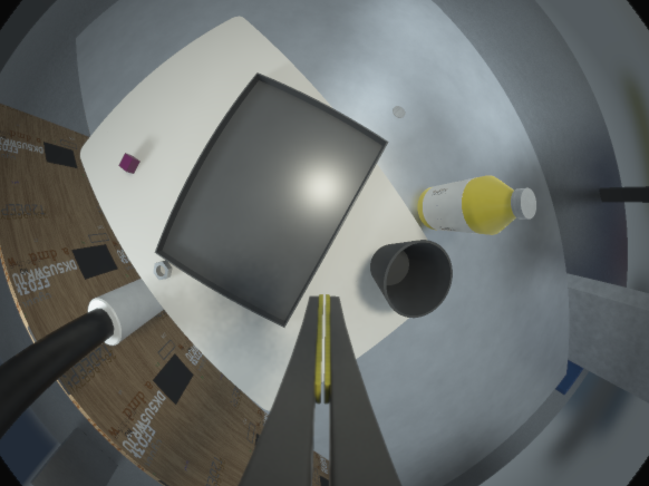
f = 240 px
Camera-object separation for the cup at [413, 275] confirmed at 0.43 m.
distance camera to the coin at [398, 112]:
0.421 m
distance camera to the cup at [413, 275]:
0.43 m
